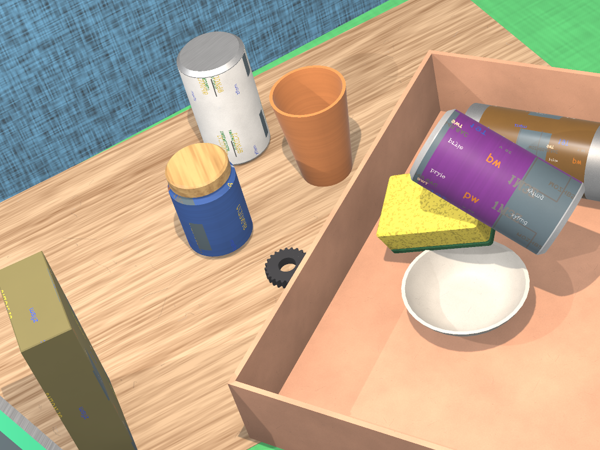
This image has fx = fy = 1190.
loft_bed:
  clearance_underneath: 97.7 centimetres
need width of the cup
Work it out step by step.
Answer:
Distance from the camera ≈ 108.4 cm
Endpoints: (282, 129), (348, 123)
Span in pixels = √((348 − 282)² + (129 − 123)²) = 66 px
Physical span = distance from the camera × span in pixels / focal length = 108.4 × 66 / 1190 = 6.0 cm
